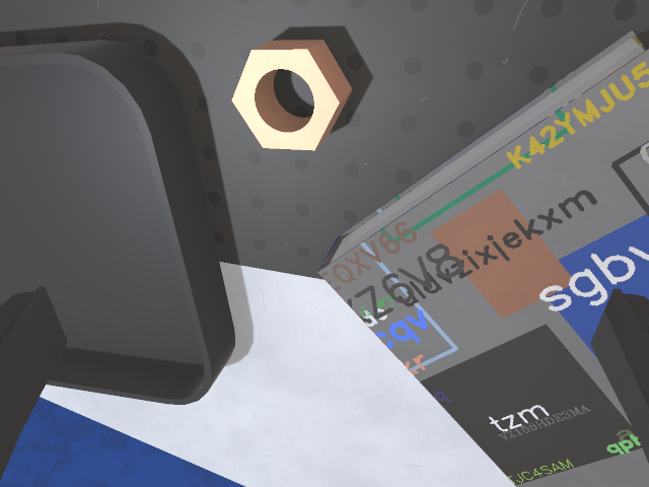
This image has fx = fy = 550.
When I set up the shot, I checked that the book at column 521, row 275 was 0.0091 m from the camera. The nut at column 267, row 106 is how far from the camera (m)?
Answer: Looks like 0.225 m.
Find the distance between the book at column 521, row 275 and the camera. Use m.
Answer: Roughly 0.205 m. The 0.0091 m figure must have the wrong number or unit.
